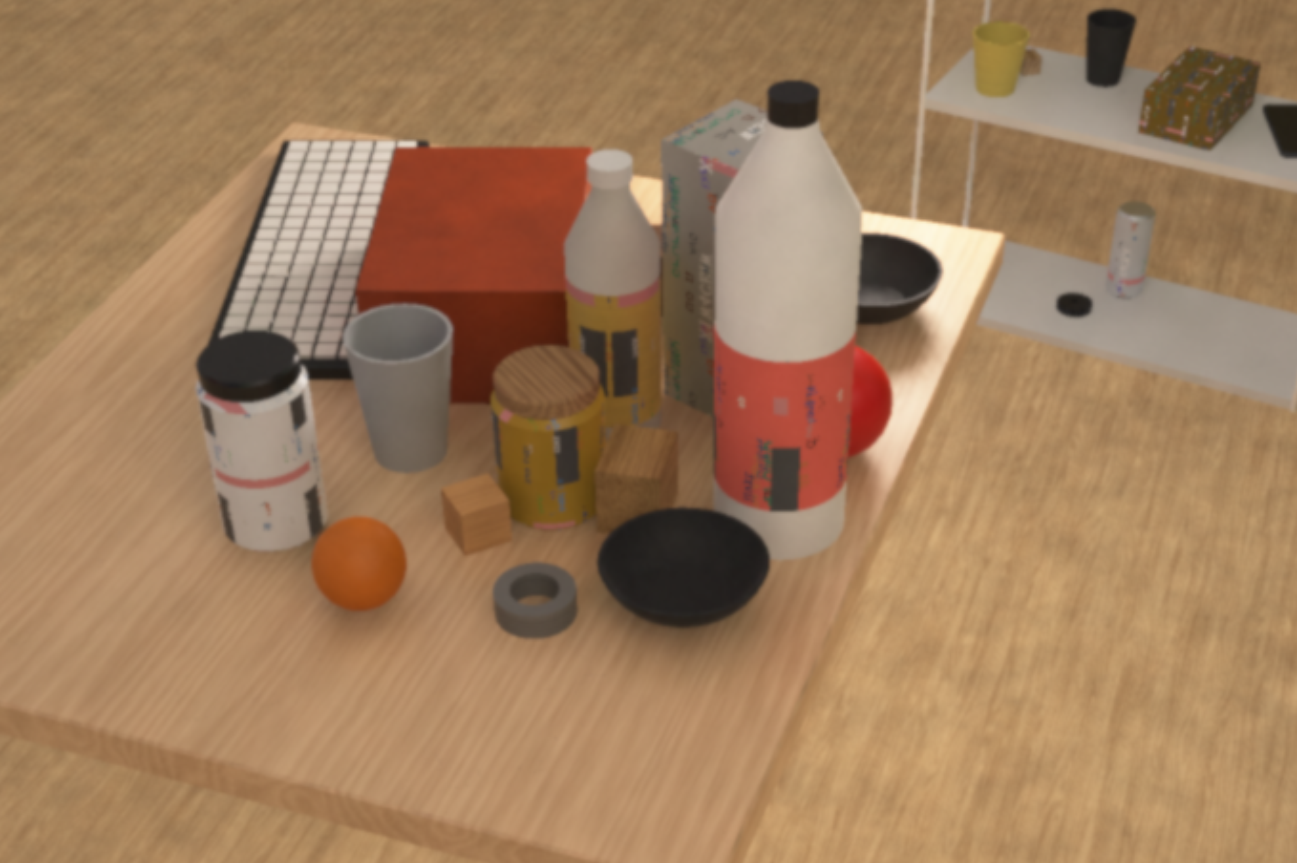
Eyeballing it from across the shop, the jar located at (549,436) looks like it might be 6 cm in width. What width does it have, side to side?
around 7 cm
